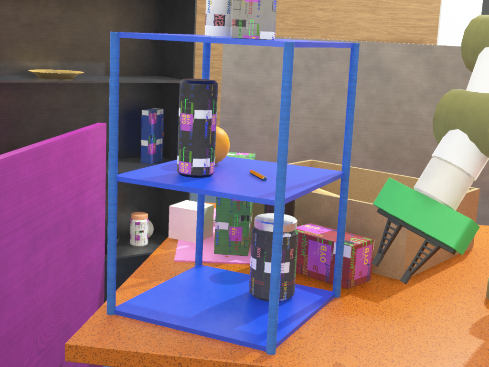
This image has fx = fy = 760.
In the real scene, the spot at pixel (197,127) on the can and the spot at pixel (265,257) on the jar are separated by 23 centimeters, point to point.
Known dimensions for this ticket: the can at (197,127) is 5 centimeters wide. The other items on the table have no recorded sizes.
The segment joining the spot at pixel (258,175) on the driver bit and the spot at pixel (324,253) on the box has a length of 24 centimeters.
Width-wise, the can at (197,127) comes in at 5 centimeters.
